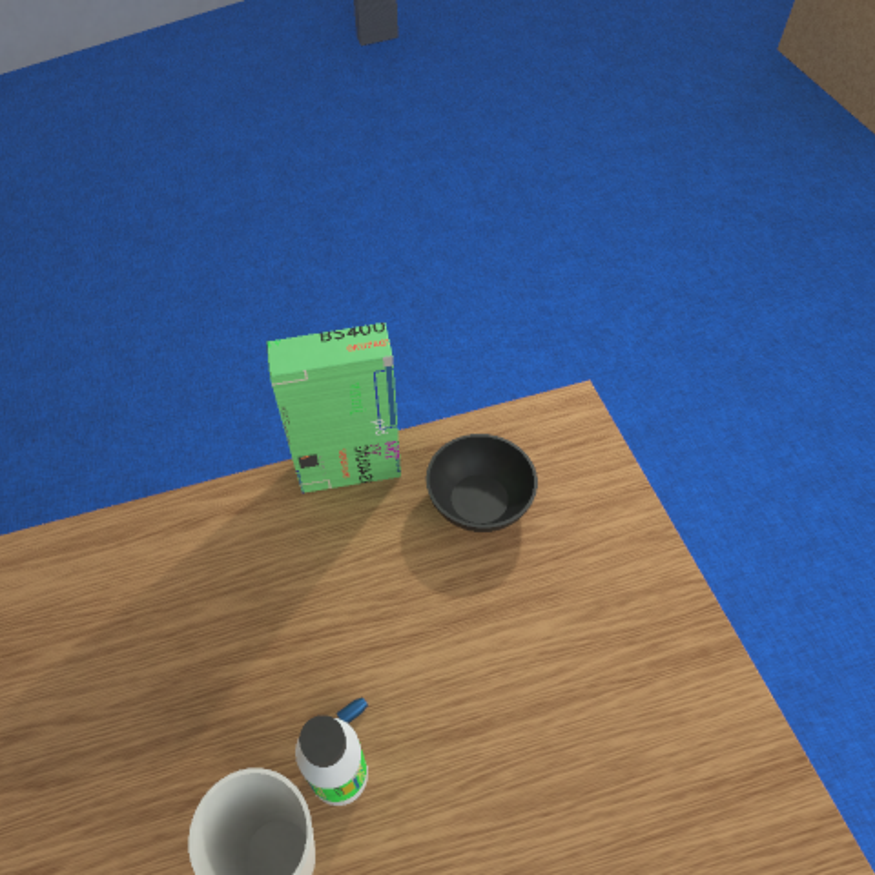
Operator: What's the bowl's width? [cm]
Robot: 9.8
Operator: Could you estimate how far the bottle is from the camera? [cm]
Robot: 49.9
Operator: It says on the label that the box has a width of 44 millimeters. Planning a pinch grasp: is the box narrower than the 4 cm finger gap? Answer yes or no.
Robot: no
